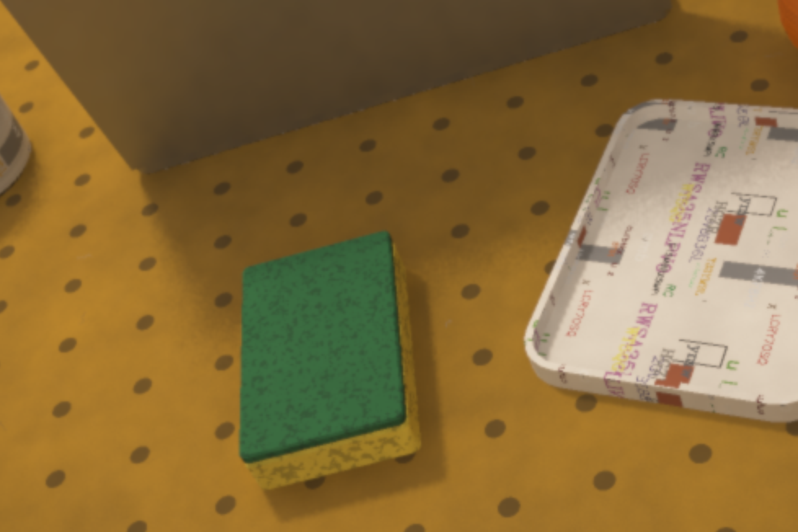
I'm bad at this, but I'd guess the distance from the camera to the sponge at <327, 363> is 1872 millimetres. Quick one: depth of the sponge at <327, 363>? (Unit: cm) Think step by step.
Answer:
Physical size ≈ 7.8 cm
Edge pixels: (241, 367), (411, 352)
Size in pixels = √((411 - 241)² + (367 - 352)²) = 171 px
Focal length ≈ 1480 px
Distance from the camera = focal length × physical size / size in pixels = 1480 × 7.8 / 171 = 67.5 cm
